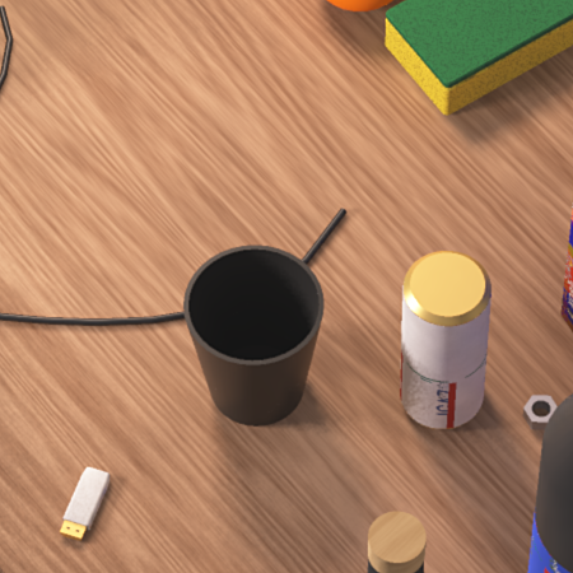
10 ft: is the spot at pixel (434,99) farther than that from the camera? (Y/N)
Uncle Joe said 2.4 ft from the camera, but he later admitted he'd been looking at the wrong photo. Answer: N
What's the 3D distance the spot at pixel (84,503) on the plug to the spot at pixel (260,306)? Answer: 0.5 ft
